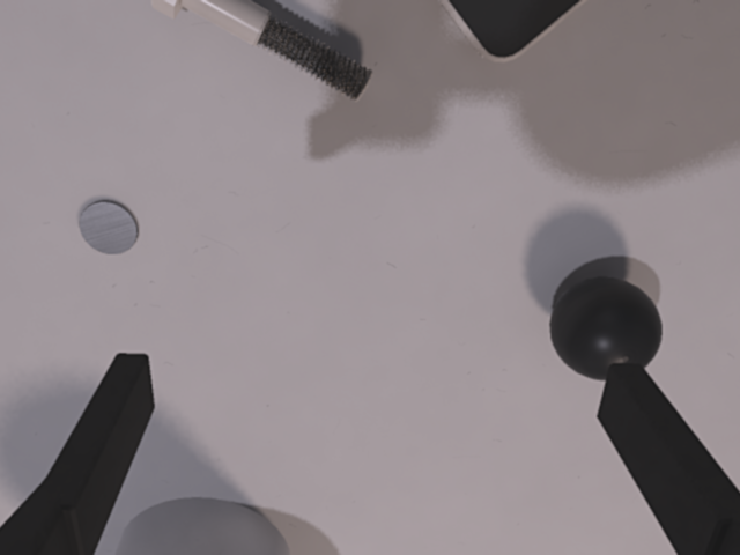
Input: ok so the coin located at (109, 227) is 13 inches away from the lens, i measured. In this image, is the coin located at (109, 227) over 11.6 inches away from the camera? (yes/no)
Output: yes
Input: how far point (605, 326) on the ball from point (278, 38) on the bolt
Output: roughly 8.1 inches
